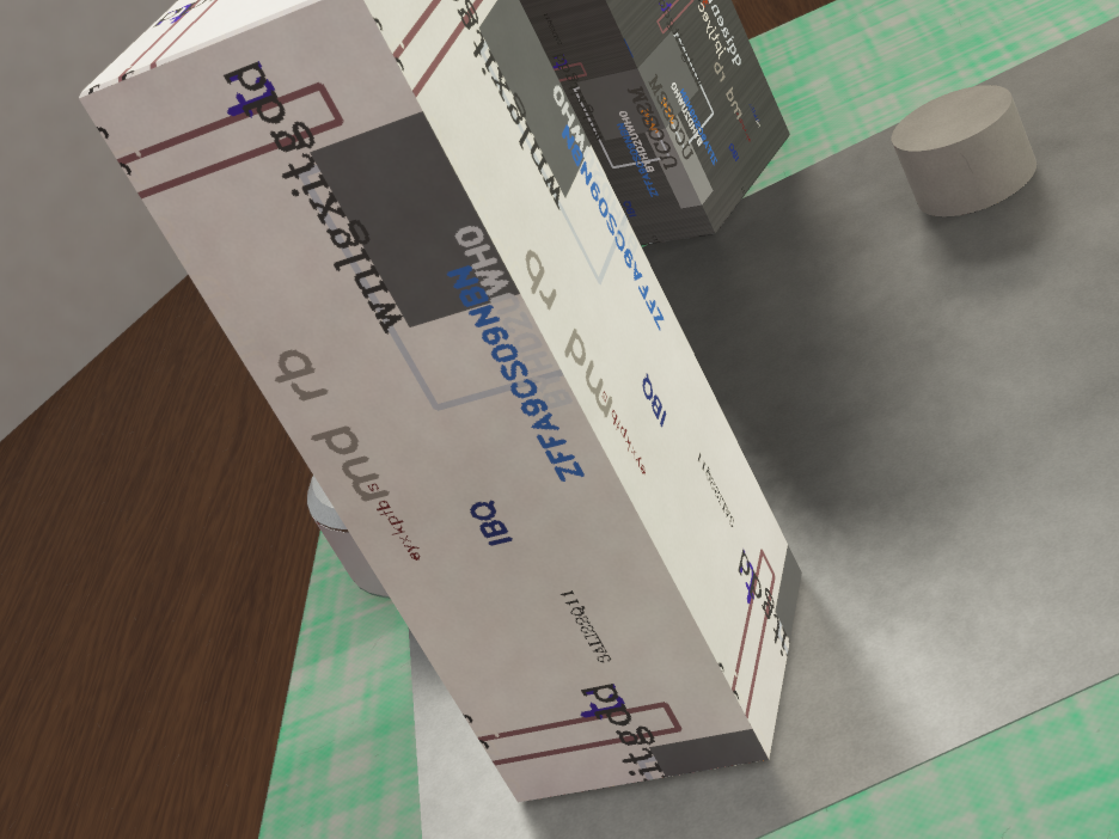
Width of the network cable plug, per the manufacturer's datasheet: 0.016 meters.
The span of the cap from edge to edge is 0.04 meters.
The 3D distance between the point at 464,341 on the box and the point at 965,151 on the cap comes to 0.27 meters.
